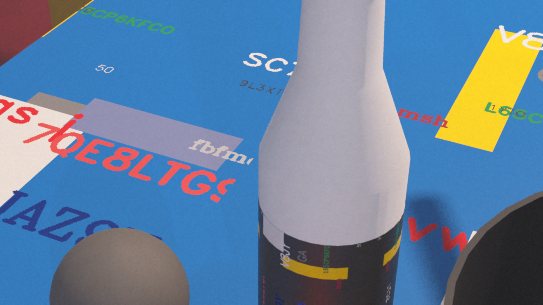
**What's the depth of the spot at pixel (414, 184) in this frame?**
approx. 57.6 cm

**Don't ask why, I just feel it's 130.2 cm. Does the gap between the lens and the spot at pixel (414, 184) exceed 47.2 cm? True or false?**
true

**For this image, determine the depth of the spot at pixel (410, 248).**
approx. 52.7 cm

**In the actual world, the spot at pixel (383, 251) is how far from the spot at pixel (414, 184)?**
approx. 21.4 cm

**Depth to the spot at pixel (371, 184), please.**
approx. 34.4 cm

